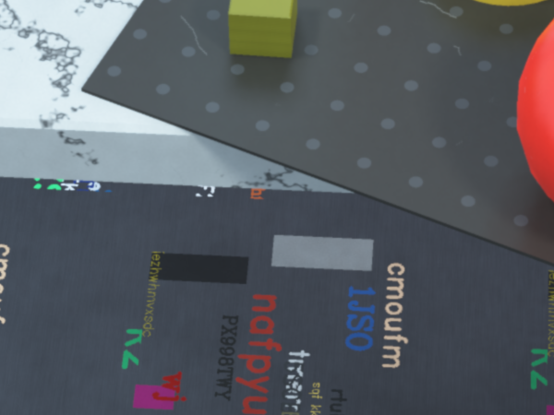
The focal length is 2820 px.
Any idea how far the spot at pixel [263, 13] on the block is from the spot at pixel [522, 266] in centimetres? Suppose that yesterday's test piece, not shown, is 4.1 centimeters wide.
Around 82.5 centimeters.
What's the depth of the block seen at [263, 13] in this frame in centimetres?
Around 86.4 centimeters.
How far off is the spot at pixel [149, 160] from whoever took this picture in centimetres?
Around 87.5 centimeters.
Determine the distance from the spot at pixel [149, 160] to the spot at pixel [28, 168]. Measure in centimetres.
Around 3.9 centimeters.
